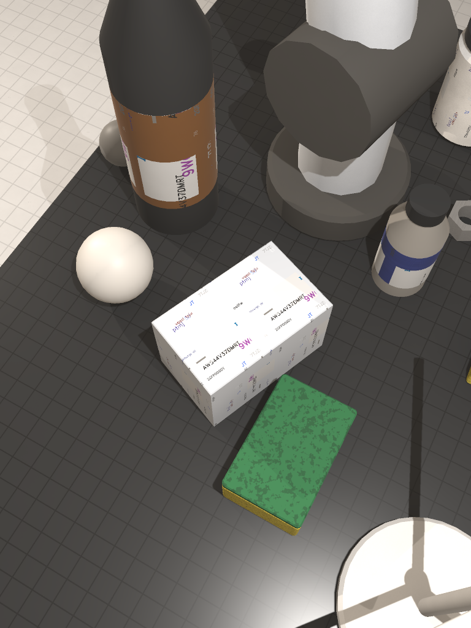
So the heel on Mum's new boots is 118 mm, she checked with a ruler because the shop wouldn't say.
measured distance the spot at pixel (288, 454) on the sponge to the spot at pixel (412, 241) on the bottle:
184 mm
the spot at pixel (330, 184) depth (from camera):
563 mm
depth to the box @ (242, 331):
472 mm
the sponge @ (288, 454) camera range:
467 mm
